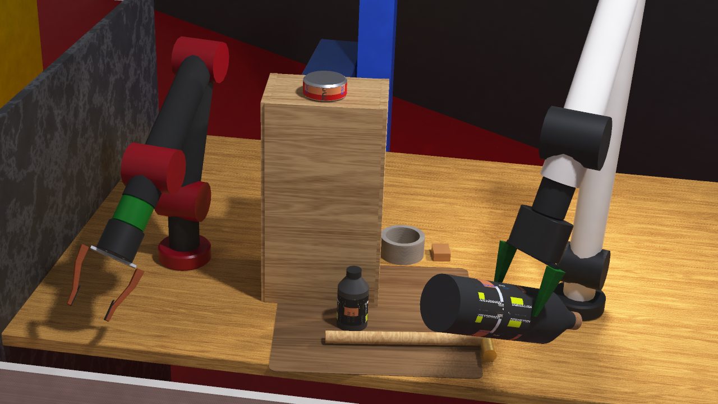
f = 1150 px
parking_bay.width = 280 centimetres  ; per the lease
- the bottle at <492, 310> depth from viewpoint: 174 centimetres
